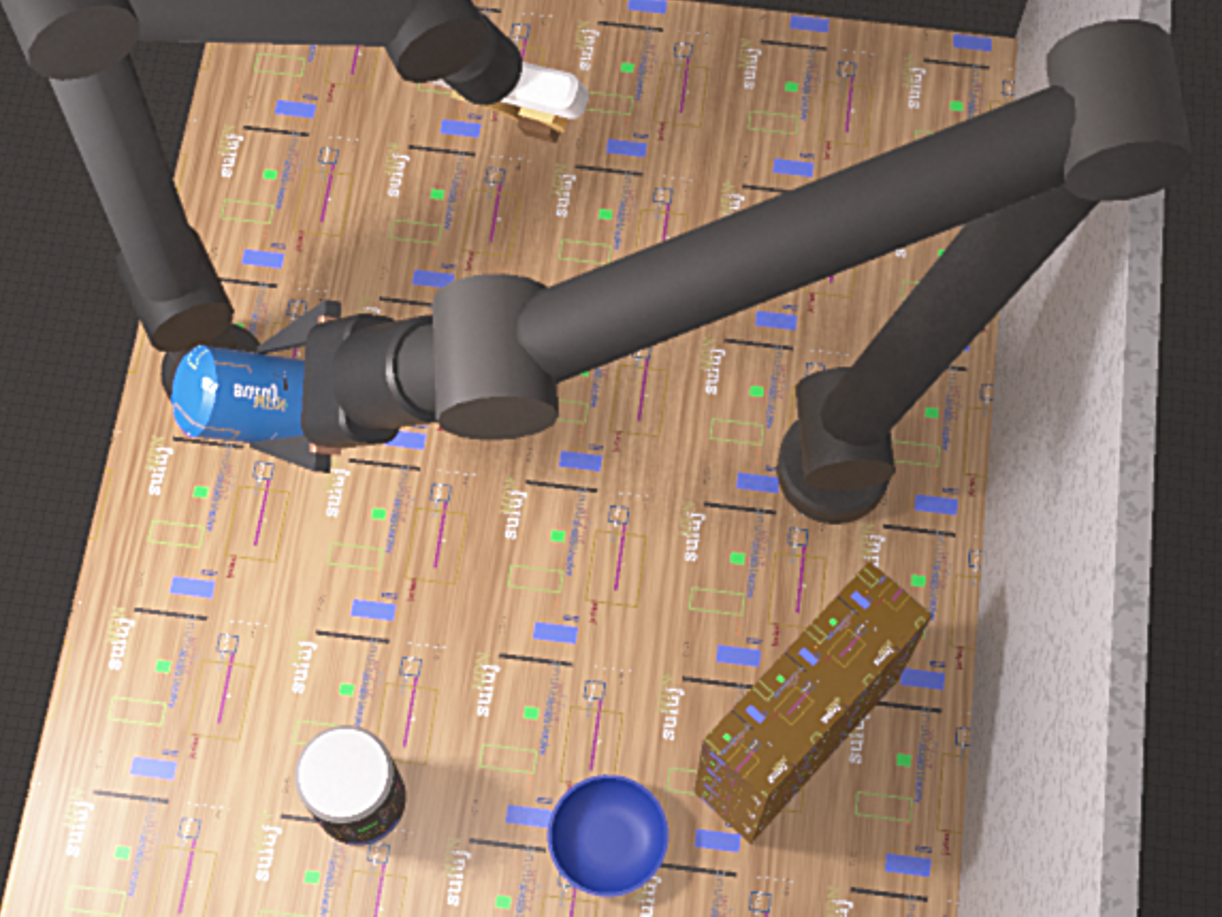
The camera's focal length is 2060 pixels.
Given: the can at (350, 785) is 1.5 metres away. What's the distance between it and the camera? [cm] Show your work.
Distance = 150.0 cm (from the question)
No estimate is needed, so the answer is 150.0 cm.
